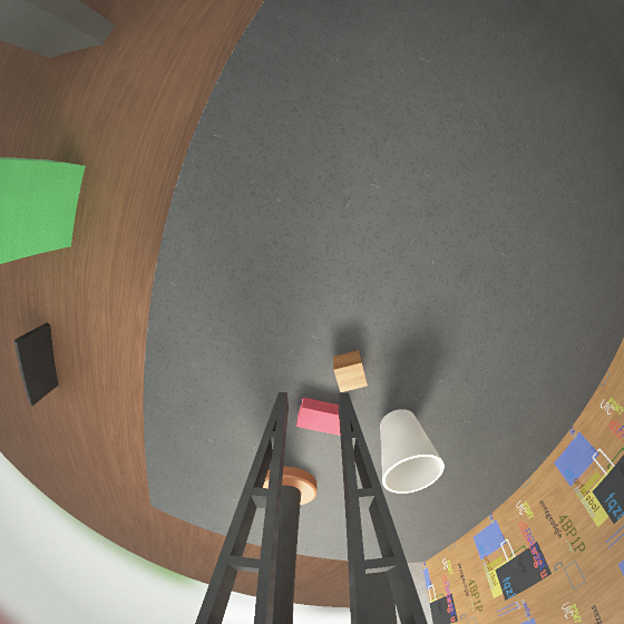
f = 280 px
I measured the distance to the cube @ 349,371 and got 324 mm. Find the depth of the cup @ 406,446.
approx. 299 mm
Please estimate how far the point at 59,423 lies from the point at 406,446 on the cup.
approx. 2821 mm
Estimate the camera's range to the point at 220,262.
approx. 324 mm
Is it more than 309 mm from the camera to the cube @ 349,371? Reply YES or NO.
YES
